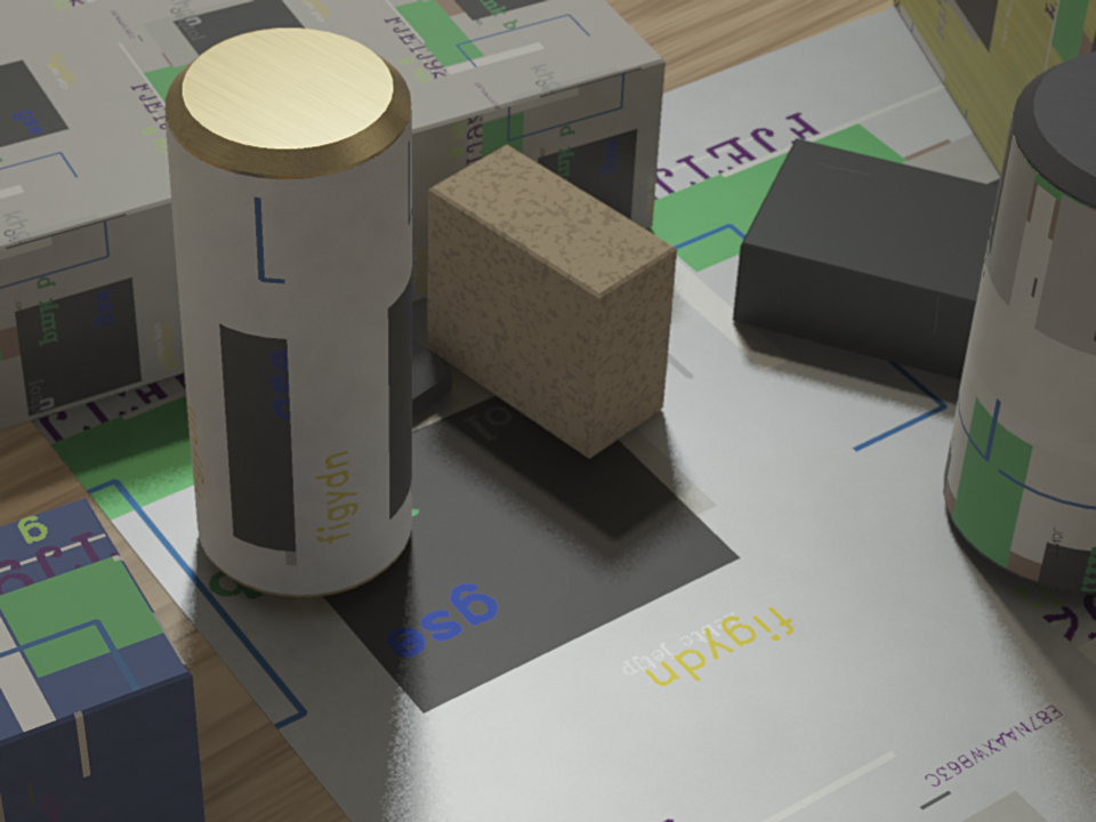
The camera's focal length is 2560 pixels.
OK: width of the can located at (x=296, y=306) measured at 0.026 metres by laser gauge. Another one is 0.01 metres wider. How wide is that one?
0.036 metres
